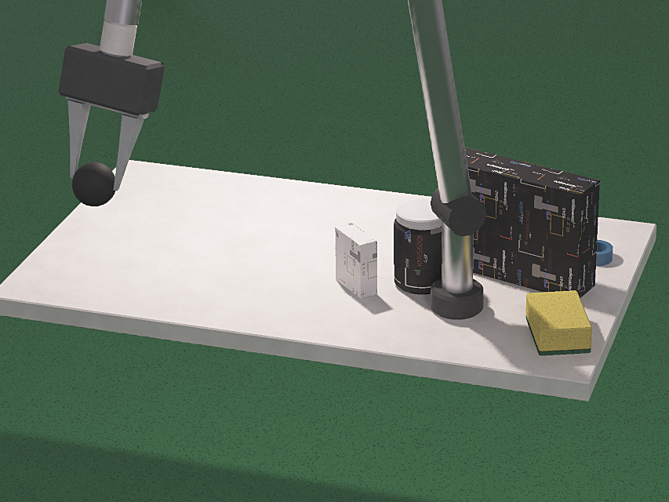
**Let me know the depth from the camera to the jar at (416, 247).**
303cm.

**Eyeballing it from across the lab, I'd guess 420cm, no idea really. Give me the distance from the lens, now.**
303cm.

